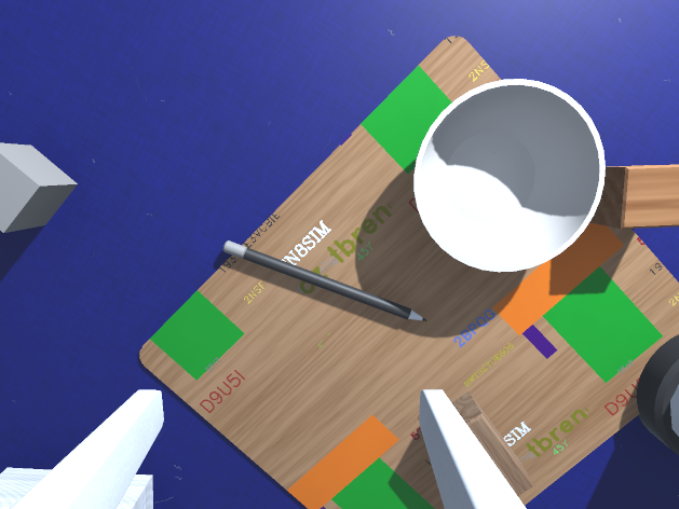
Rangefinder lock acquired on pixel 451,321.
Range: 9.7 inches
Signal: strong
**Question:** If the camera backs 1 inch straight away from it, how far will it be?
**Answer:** 10.7 inches

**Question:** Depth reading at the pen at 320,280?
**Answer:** Roughly 9.3 inches

